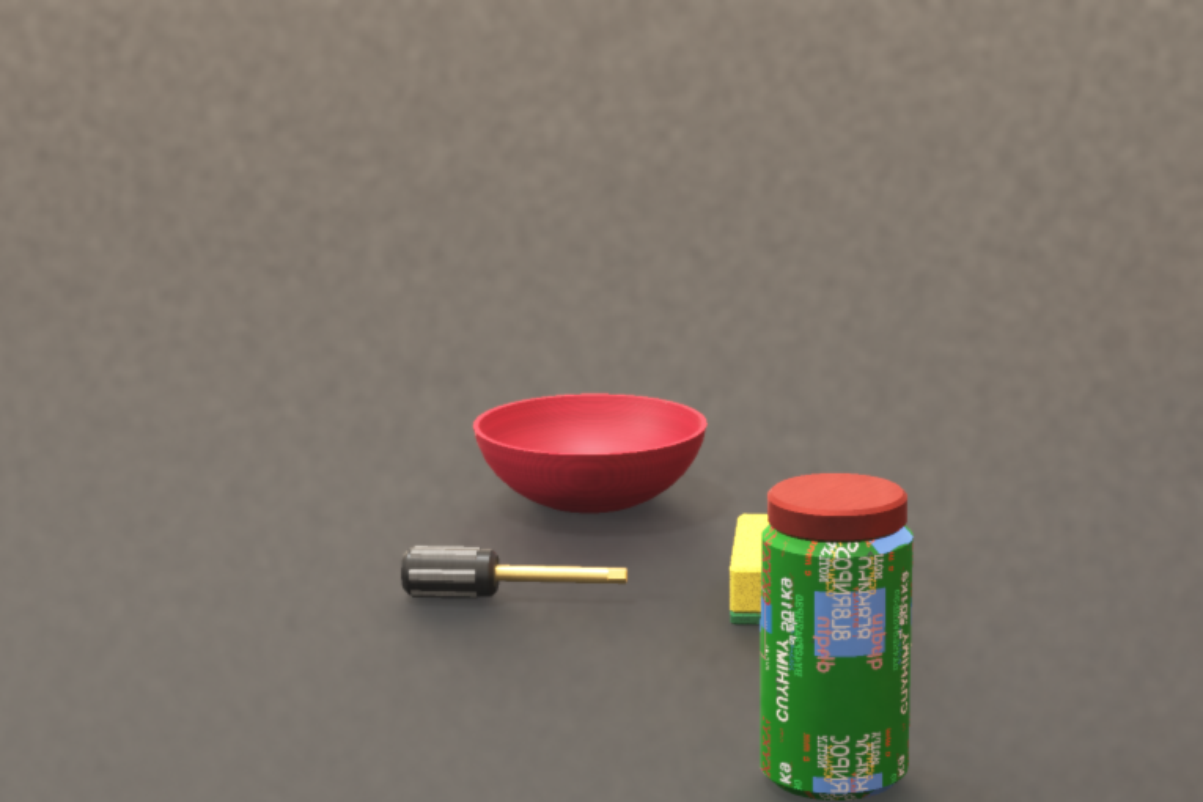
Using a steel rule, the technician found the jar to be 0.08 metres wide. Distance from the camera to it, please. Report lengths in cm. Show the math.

Real size ≈ 8.0 cm, as given
Endpoints: (762, 636), (910, 637)
Size in pixels = sqrt((910 - 762)^2 + (637 - 636)^2) = 148 px
Focal length ≈ 2980 px
Distance from the camera = focal length * real size / size in pixels = 2980 * 8.0 / 148 = 161.1 cm
